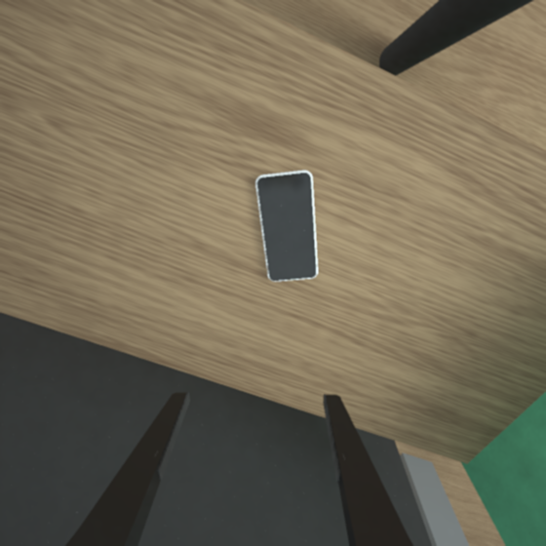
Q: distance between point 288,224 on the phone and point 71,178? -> 298 mm.
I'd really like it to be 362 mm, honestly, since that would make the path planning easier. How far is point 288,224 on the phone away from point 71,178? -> 298 mm.
